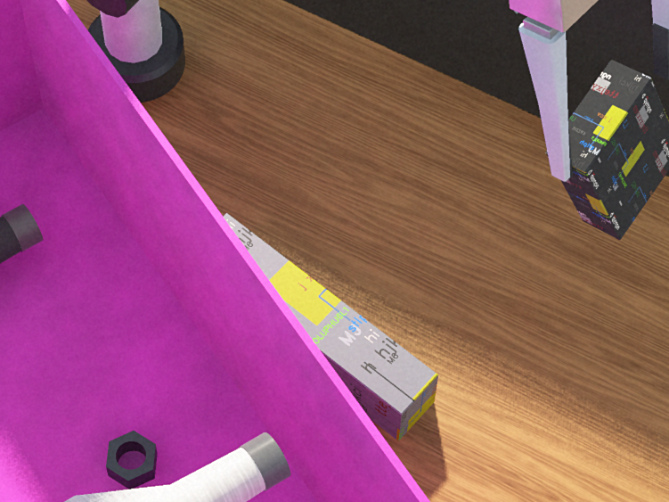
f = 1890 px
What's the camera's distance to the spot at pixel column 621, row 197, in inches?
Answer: 44.2 inches
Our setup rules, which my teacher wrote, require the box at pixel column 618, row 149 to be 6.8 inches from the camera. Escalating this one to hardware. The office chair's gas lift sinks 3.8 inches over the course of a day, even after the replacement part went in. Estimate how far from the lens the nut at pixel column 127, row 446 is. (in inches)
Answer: 50.8 inches
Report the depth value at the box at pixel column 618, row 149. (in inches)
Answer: 43 inches
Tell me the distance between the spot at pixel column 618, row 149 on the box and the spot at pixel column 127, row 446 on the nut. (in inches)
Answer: 16.2 inches
